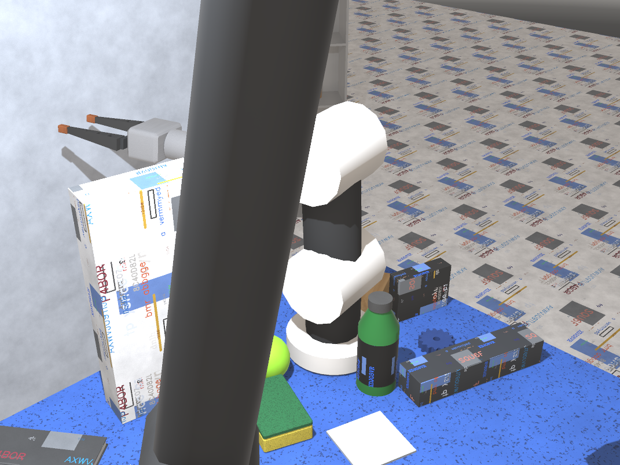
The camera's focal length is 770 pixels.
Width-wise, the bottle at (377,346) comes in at 5.1 cm.
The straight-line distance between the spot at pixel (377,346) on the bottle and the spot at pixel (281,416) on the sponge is 14.6 cm.
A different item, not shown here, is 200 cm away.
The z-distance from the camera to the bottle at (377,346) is 94.9 cm.
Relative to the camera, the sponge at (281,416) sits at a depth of 92.2 cm.
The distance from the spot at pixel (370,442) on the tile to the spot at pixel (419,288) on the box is 28.5 cm.
